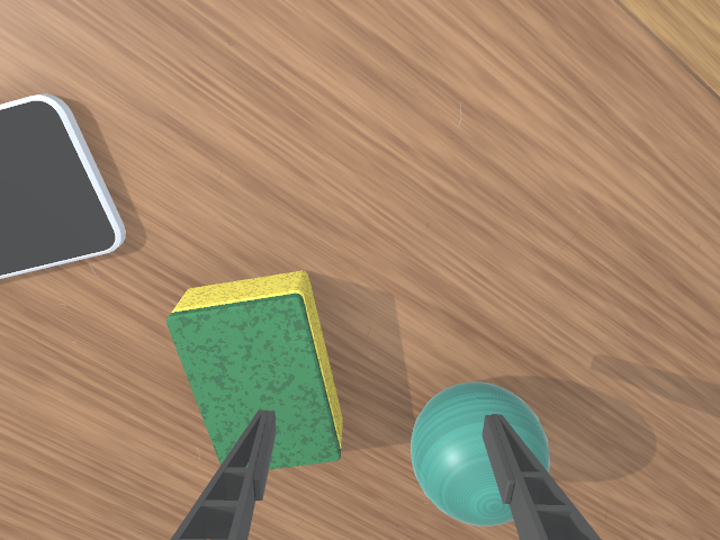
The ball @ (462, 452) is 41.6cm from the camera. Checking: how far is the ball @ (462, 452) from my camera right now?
41.6cm from the camera.
